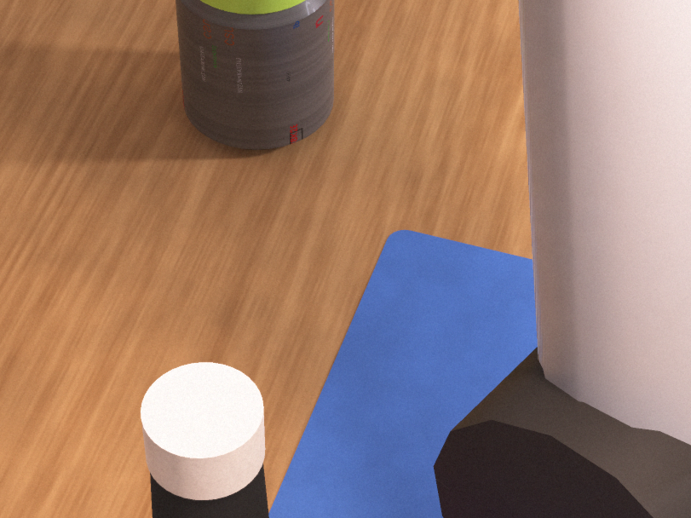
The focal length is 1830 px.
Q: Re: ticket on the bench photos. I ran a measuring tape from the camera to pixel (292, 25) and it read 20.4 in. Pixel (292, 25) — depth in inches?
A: 20.4
